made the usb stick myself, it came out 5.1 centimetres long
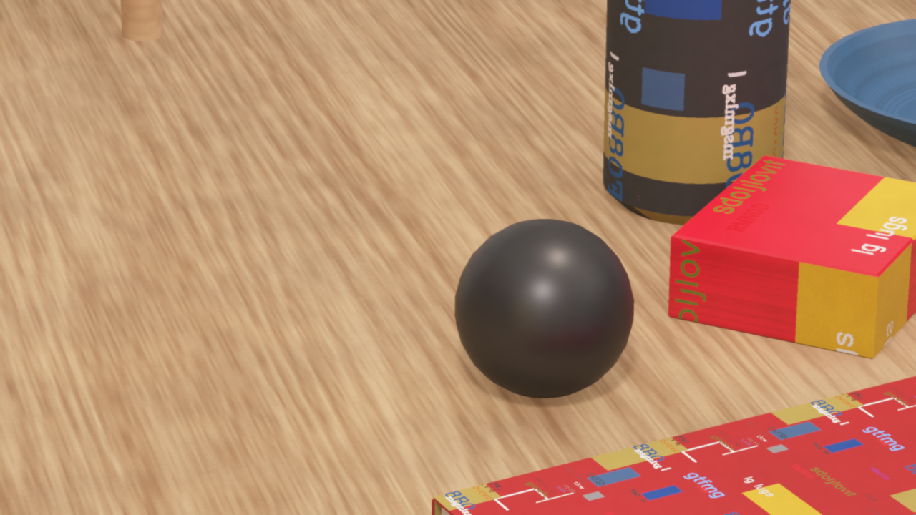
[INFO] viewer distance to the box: 100.3 centimetres
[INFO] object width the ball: 5.6 centimetres
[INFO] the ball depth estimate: 94.3 centimetres
